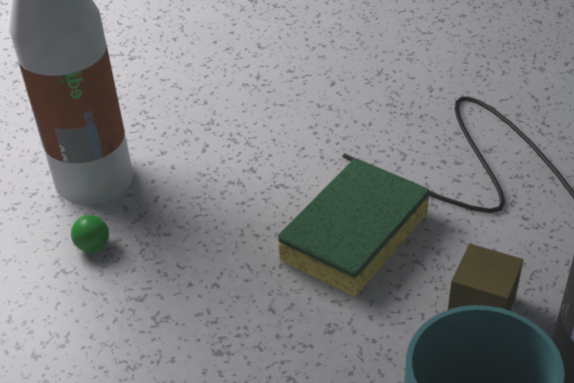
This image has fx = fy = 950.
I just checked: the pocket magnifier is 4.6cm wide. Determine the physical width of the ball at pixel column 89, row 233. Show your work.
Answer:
Depth ≈ 66.3 cm
Endpoints: (70, 233), (108, 233)
Apparent size = 108 - 70 = 38 px
Physical size = depth * apparent size / focal length = 66.3 * 38 / 950 = 2.7 cm
